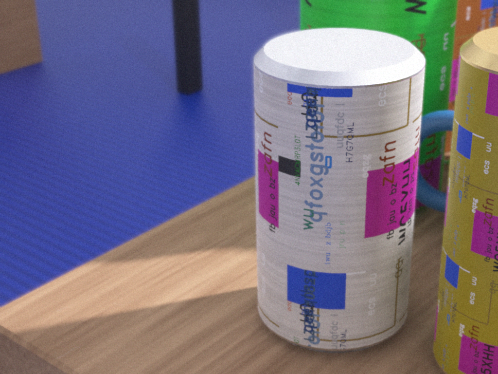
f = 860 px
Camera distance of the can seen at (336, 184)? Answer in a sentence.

Relative to the camera, the can seen at (336, 184) sits at a depth of 32 cm.

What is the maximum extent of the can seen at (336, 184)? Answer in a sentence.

The true length of the can seen at (336, 184), not its pixel size, is 13.3 cm.

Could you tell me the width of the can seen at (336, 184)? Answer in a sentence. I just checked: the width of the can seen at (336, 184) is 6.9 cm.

The physical width of the can seen at (336, 184) comes out to 6.9 cm.

